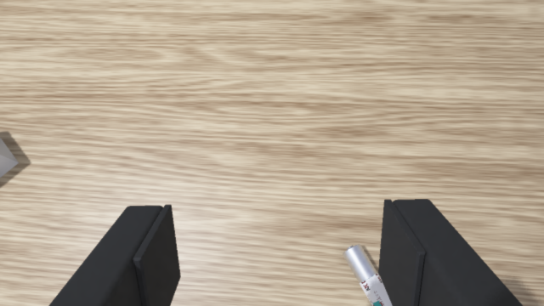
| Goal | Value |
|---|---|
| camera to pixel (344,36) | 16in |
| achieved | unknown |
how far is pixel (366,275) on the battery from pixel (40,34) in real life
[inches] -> 14.3in.
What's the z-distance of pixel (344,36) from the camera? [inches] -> 12.9in.
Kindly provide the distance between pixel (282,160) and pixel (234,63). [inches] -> 4in.
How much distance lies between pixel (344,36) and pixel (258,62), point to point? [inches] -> 3.1in.
